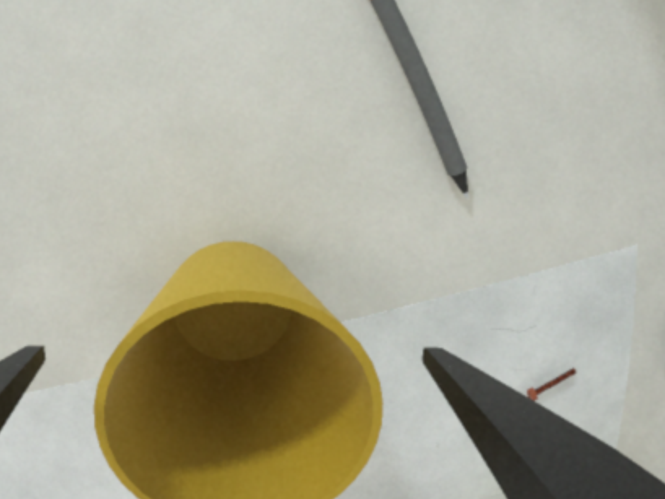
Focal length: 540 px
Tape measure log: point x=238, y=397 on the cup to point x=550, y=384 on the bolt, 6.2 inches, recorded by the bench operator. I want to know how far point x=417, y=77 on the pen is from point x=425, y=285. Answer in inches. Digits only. 3.4
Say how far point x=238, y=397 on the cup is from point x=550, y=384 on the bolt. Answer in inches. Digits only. 6.2
